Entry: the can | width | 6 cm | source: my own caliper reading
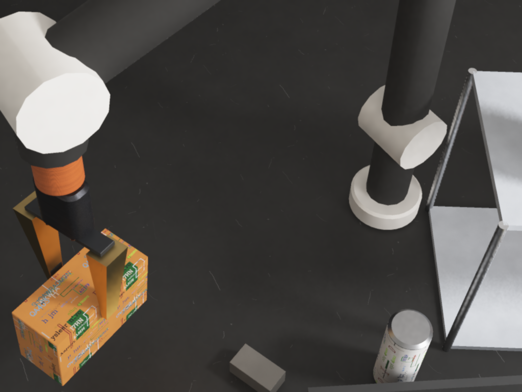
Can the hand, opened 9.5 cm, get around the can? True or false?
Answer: True
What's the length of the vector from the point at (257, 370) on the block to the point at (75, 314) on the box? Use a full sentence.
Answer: The vector from the point at (257, 370) on the block to the point at (75, 314) on the box has a length of 30.9 cm.
